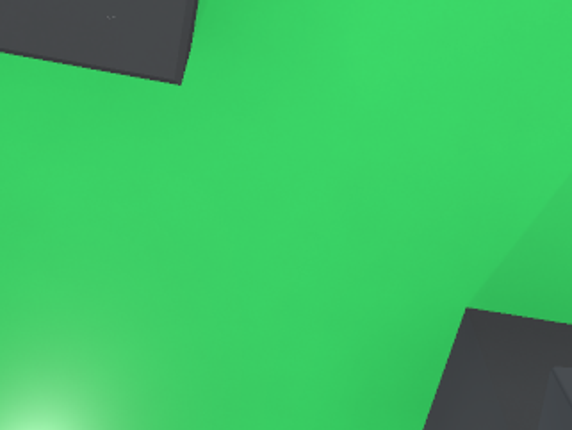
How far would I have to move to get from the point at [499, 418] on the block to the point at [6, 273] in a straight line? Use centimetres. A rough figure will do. 12 centimetres
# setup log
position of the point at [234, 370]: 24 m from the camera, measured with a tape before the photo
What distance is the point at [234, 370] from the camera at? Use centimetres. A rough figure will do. About 24 centimetres, going by the photo. Is 24 m a typo?
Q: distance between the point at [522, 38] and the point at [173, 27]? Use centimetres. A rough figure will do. 8 centimetres
